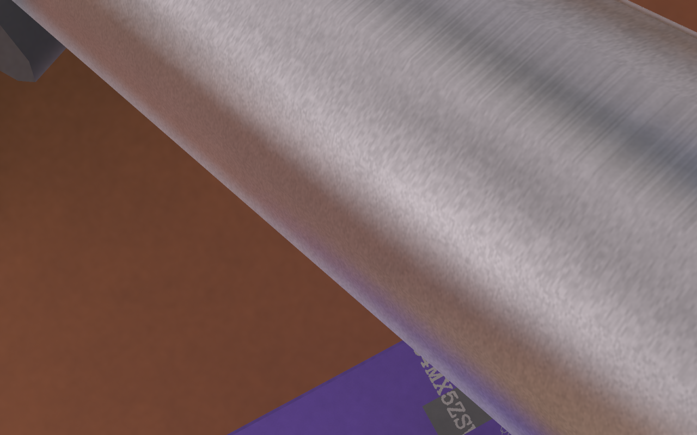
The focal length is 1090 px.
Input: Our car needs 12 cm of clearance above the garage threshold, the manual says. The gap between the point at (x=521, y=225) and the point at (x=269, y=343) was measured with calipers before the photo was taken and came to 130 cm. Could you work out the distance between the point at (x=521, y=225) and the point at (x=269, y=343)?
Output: 130 cm
